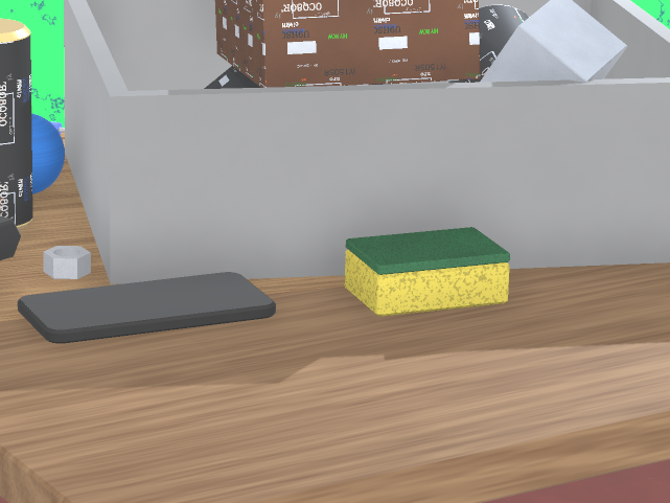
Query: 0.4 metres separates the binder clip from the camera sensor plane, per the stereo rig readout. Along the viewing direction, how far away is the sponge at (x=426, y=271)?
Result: roughly 1.6 metres
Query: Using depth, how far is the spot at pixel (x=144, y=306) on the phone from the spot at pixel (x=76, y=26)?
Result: roughly 0.3 metres
